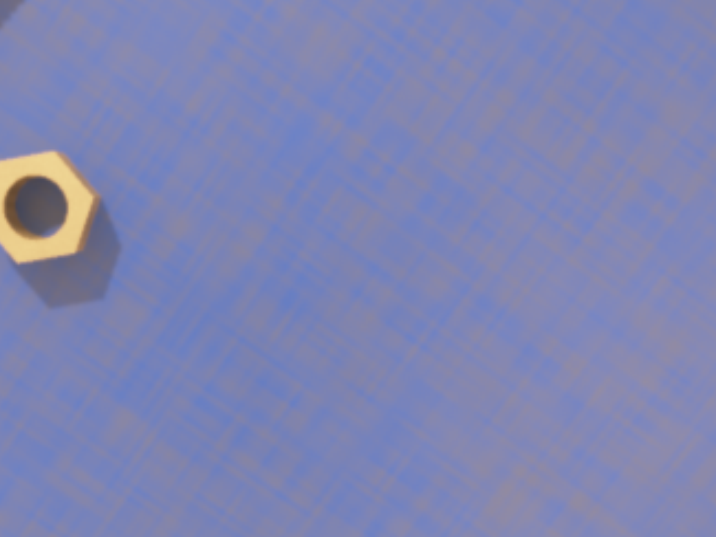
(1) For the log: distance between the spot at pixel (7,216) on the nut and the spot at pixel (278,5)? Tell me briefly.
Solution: Straight line: 66 millimetres.
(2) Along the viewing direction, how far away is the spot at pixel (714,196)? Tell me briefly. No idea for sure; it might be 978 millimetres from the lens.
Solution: 216 millimetres or so.
